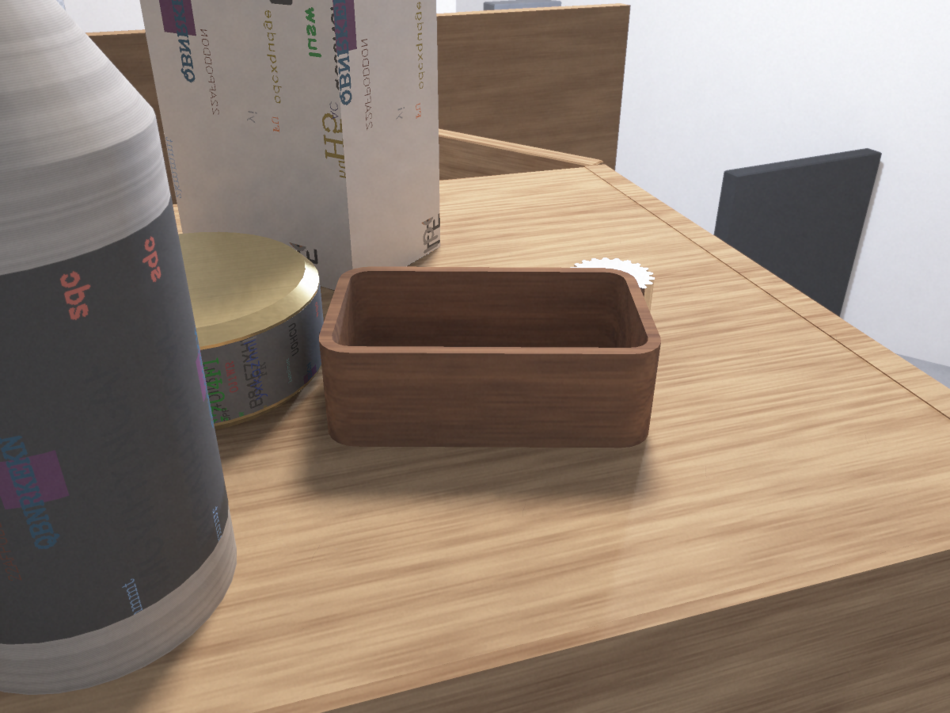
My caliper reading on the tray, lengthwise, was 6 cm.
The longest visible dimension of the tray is 6 cm.
